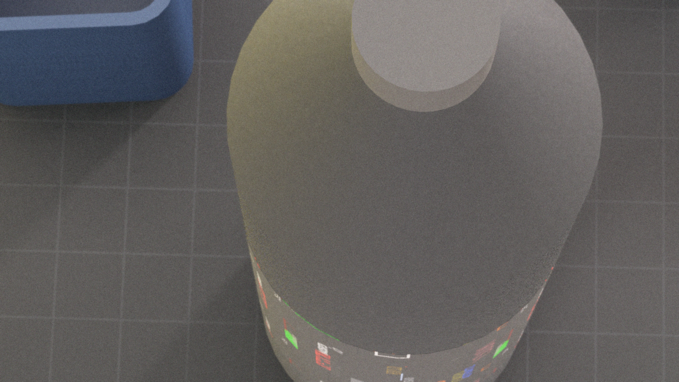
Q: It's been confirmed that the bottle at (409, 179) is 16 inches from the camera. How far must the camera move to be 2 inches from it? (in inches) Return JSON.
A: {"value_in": 14}
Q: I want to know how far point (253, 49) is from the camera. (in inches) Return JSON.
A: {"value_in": 17}
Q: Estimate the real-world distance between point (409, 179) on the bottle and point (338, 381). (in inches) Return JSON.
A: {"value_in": 6}
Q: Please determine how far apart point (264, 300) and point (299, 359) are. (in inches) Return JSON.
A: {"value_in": 1}
